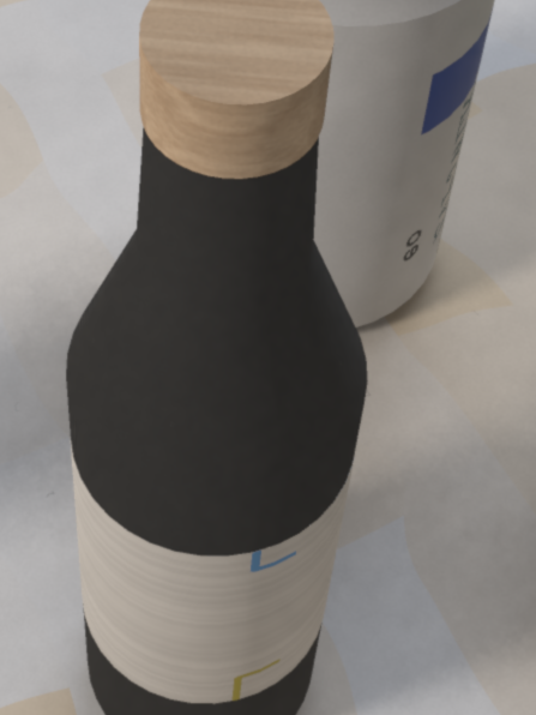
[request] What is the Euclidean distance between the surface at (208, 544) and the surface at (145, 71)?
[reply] Approx. 0.111 metres.
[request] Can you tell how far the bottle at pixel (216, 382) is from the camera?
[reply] Approx. 0.299 metres.
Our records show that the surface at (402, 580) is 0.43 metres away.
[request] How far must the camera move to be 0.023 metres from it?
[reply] 0.407 metres.
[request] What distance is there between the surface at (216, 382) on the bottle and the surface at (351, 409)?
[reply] Approx. 0.033 metres.
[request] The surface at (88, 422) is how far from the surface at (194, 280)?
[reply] Approx. 0.047 metres.
